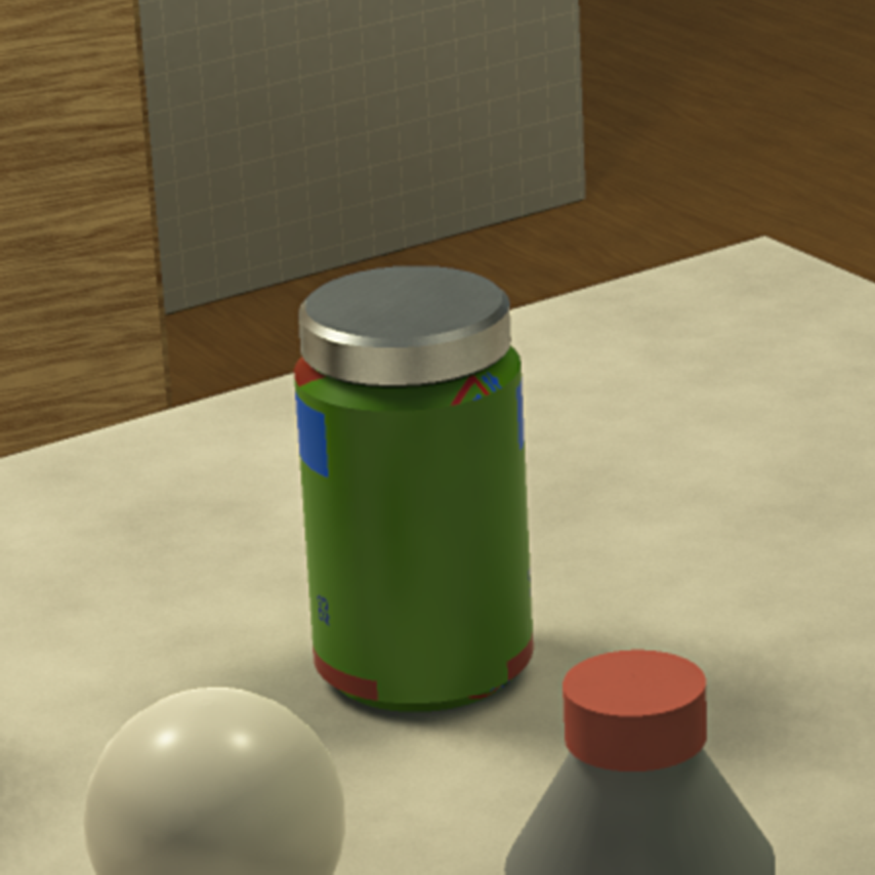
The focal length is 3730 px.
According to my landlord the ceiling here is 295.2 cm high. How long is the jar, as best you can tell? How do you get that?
Depth ≈ 106.9 cm
Endpoints: (400, 266), (430, 709)
Apparent size = √((430 - 400)² + (709 - 266)²) = 444 px
Actual size = depth × apparent size / focal length = 106.9 × 444 / 3730 = 12.7 cm
